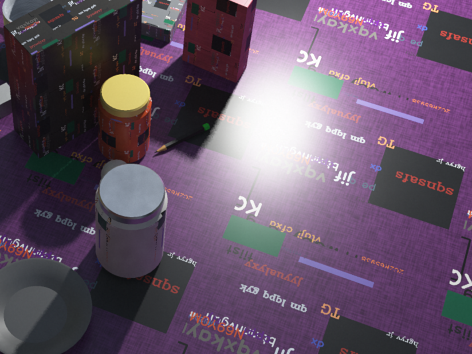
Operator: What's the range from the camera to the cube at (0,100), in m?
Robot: 1.54 m.
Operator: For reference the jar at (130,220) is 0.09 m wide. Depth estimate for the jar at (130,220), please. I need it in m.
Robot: 1.34 m.
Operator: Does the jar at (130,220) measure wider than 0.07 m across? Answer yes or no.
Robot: Yes.
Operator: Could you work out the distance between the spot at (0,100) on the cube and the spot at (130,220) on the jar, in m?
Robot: 0.36 m.
